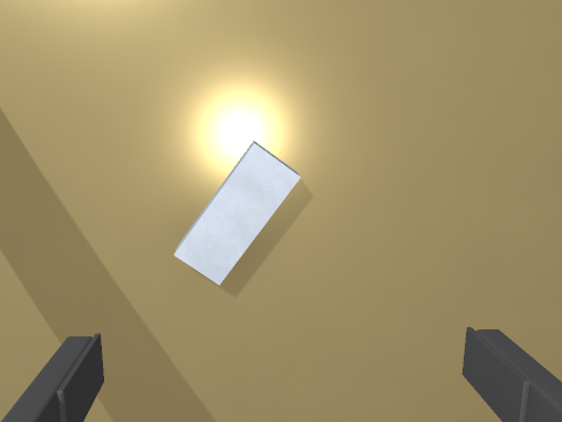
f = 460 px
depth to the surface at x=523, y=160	38 cm.
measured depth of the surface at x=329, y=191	37 cm.
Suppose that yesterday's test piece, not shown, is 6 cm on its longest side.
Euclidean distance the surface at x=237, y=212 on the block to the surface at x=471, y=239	20 cm.
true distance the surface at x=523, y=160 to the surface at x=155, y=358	35 cm.
